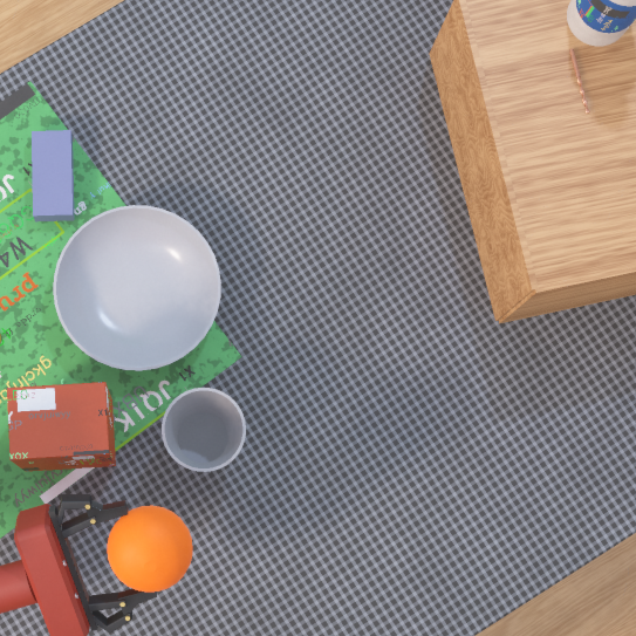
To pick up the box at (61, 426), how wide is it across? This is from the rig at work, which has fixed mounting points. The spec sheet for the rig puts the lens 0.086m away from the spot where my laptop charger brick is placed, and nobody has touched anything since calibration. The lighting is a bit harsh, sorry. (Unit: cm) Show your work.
Distance ≈ 162.0 cm
Edge pixels: (8, 430), (113, 423)
Span in pixels = √((113 − 8)² + (430 − 423)²) = 105 px
Focal length ≈ 1710 px
Physical span = distance × span in pixels ÷ focal length = 162.0 × 105 ÷ 1710 = 9.9 cm
